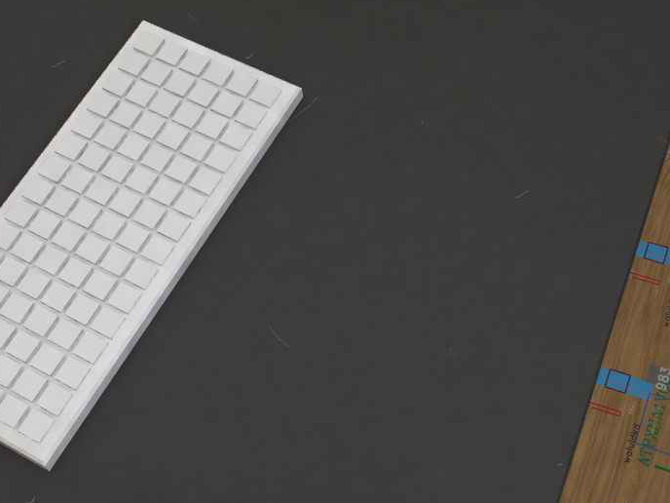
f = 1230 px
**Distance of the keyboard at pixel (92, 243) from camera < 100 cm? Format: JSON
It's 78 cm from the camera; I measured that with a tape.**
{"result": true}

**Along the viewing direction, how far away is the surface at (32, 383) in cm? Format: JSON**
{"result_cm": 74}

